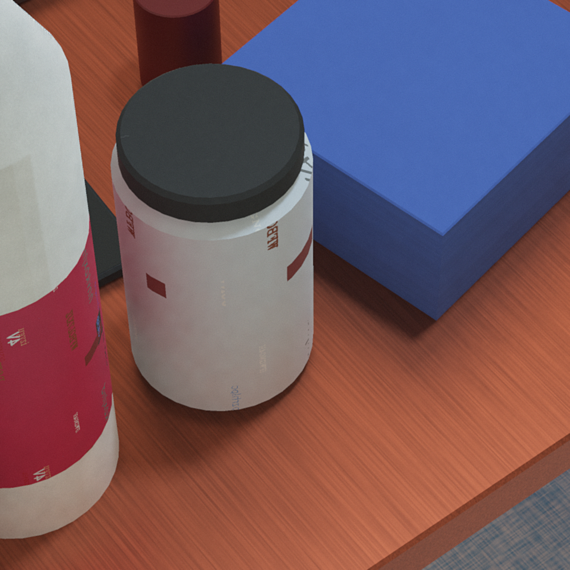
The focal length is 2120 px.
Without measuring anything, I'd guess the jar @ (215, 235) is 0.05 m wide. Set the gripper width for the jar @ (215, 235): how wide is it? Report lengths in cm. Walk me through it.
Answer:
Distance from the camera ≈ 88.0 cm
Edges: (118, 237), (312, 237)
Size in pixels = 312 - 118 = 194 px
Actual size = distance from the camera · size in pixels / focal length = 88.0 · 194 / 2120 = 8.1 cm
